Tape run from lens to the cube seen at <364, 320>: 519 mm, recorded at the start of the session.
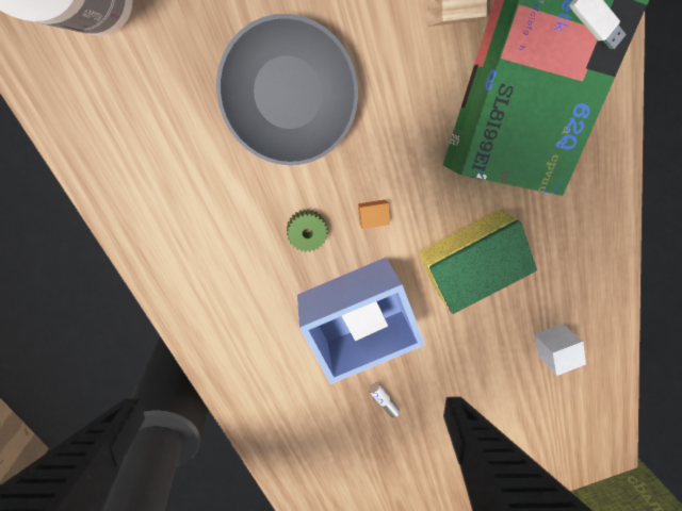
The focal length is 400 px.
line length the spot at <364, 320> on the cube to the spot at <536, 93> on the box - 327 mm
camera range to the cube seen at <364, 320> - 519 mm
